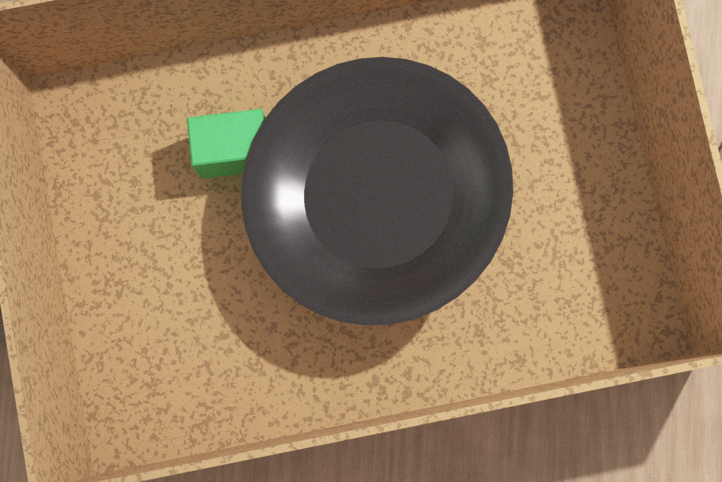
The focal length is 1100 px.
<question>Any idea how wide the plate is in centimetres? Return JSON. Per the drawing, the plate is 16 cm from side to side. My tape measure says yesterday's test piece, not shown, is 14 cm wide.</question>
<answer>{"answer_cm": 16}</answer>
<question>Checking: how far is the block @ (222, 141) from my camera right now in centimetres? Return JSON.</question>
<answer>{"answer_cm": 66.5}</answer>
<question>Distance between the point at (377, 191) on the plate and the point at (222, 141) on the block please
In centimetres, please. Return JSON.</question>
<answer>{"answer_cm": 9.8}</answer>
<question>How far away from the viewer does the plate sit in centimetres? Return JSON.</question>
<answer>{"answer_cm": 66.1}</answer>
